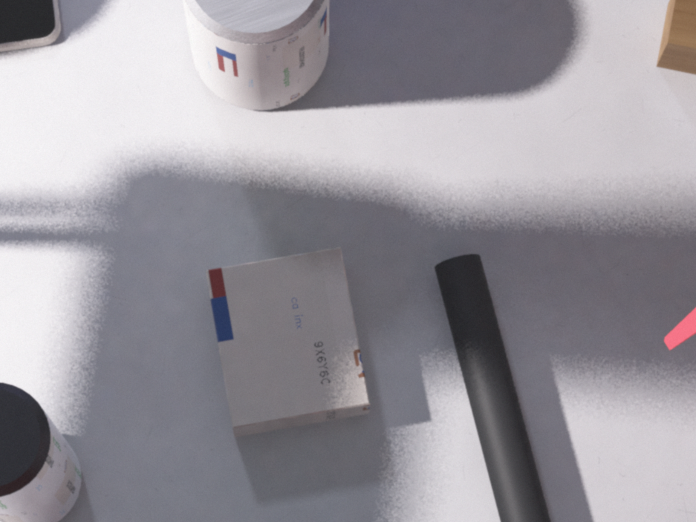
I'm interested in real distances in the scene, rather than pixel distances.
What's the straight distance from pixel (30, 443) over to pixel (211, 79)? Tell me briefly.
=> The distance from pixel (30, 443) to pixel (211, 79) is 24.9 cm.
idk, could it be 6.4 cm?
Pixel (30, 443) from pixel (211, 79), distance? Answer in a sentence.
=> Taking depth into account, pixel (30, 443) and pixel (211, 79) are 24.9 cm apart.
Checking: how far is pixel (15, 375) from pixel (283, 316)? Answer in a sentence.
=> Taking depth into account, pixel (15, 375) and pixel (283, 316) are 14.5 cm apart.
